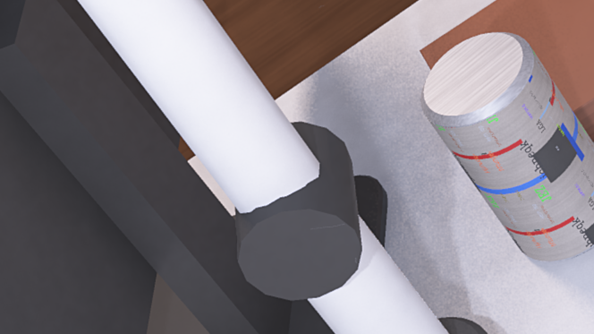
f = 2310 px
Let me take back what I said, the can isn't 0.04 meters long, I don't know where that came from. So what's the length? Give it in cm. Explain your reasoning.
Distance from the camera ~ 123.6 cm
Opposite edges: (455, 46), (590, 249)
Size in the image = sqrt((590 - 455)**2 + (249 - 46)**2) = 244 px
Actual size = distance from the camera * size in the image / focal length = 123.6 * 244 / 2310 = 13.1 cm
